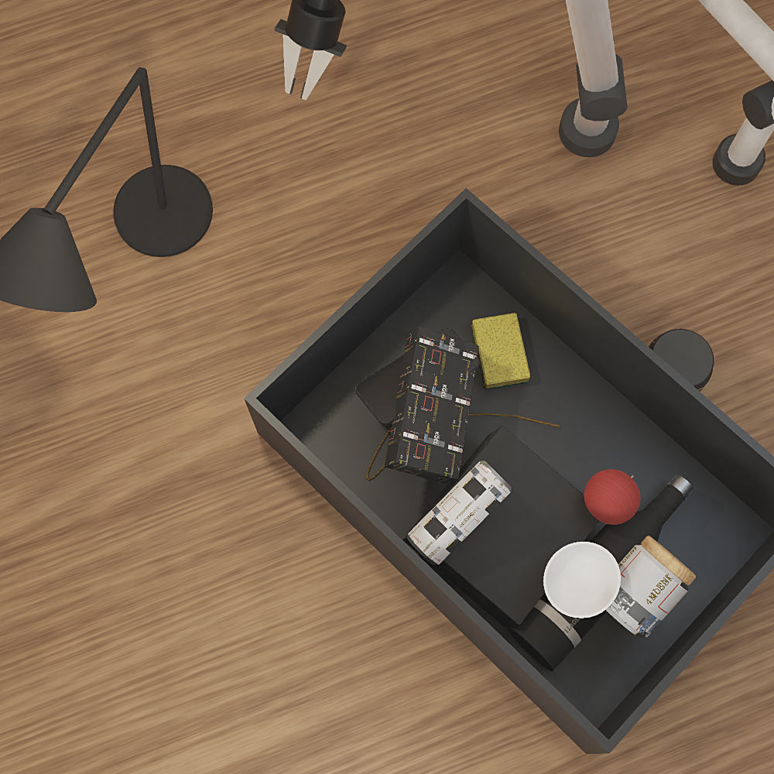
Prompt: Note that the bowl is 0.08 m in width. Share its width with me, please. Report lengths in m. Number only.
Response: 0.08

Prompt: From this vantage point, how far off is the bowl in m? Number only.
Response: 1.3

